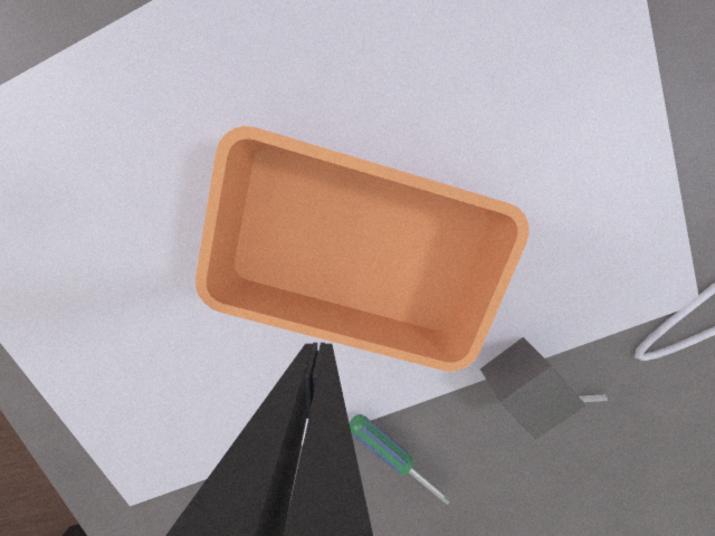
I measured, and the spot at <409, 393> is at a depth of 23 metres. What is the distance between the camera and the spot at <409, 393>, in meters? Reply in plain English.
About 0.338 metres, going by the photo. Is 23 metres a typo?

